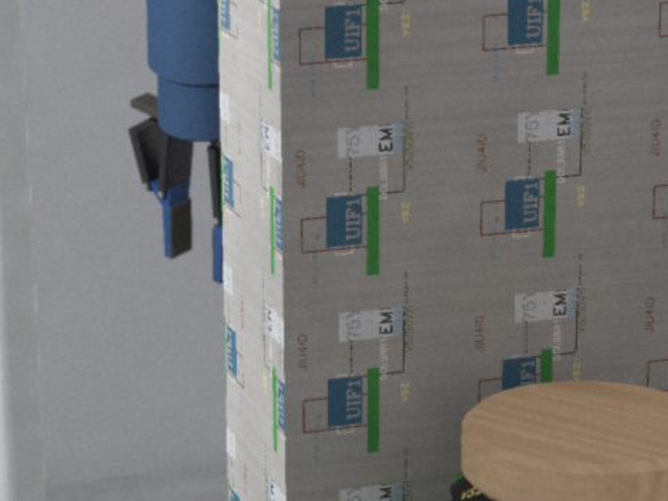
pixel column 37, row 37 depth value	352cm
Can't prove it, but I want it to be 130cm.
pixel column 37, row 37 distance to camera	352cm
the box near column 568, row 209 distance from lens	63cm
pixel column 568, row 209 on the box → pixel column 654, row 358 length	5cm
